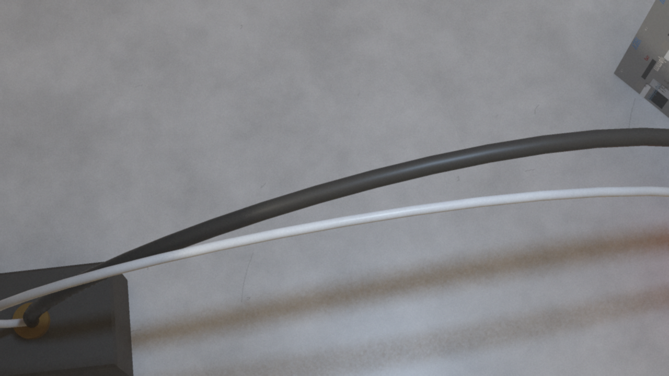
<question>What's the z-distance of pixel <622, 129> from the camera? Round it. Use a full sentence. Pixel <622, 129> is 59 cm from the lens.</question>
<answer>Pixel <622, 129> is at a depth of 59 cm.</answer>
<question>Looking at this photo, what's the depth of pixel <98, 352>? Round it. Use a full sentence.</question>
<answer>Along the camera's viewing axis, pixel <98, 352> is 74 cm out.</answer>
